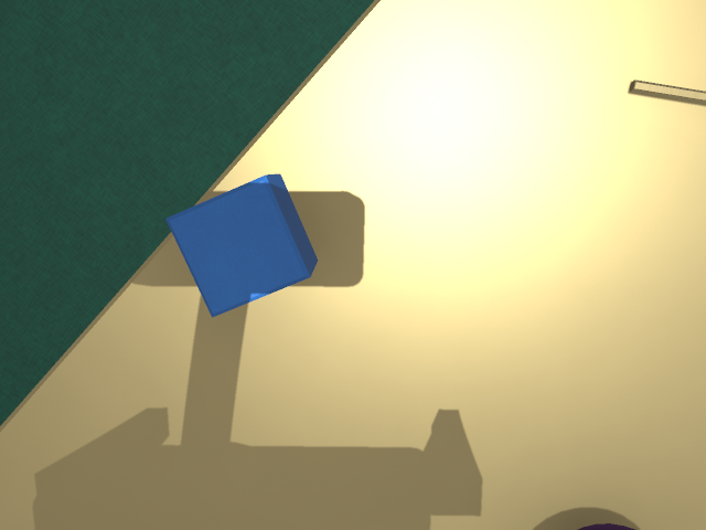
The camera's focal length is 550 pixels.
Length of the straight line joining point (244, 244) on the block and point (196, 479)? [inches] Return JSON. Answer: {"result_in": 4.5}
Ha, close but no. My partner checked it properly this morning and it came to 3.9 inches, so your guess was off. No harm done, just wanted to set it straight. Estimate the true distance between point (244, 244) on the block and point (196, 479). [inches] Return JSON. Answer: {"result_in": 3.9}
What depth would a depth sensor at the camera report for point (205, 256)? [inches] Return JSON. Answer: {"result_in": 6}
